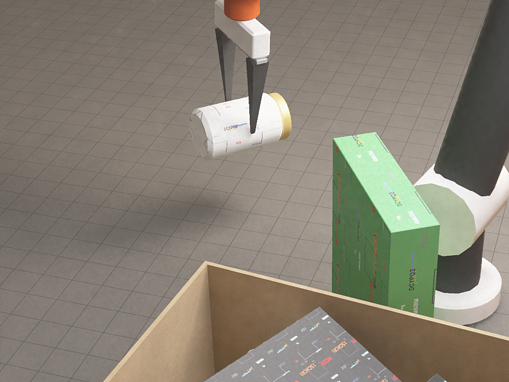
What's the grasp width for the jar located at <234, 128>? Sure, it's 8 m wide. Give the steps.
8 m can't be right, so I'll go by the picture.
Depth ≈ 155.4 cm
Opposite edges: (234, 99), (246, 150)
Size in pixels = √((246 - 234)² + (150 - 99)²) = 52 px
Focal length ≈ 1070 px
Physical size = depth · size in pixels / focal length = 155.4 · 52 / 1070 = 7.6 cm
